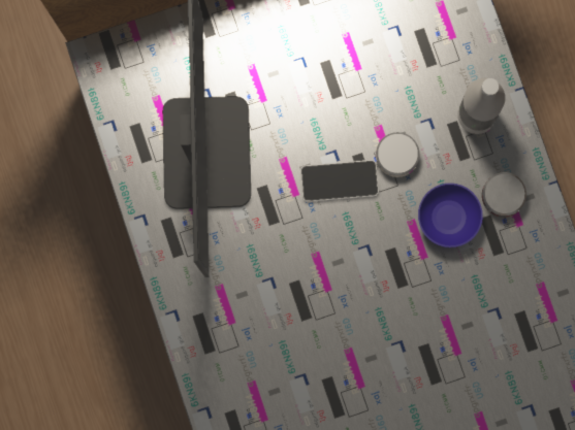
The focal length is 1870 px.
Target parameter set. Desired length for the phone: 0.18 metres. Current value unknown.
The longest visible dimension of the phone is 0.15 metres.
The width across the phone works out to 0.07 metres.
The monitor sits 3.65 metres from the camera.
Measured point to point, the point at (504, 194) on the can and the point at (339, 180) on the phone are 0.32 metres apart.
